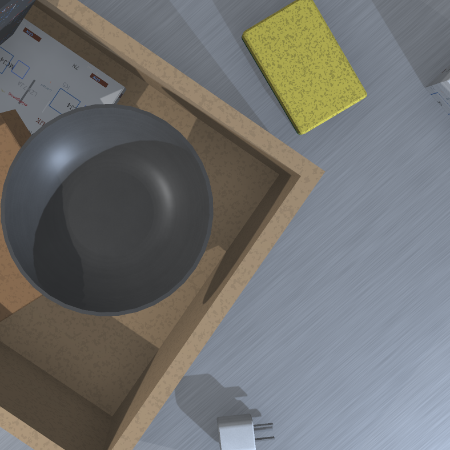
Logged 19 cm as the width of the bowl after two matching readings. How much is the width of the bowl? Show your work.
Actual span ≈ 19.0 cm (from the question)
Answer: 19.0 cm
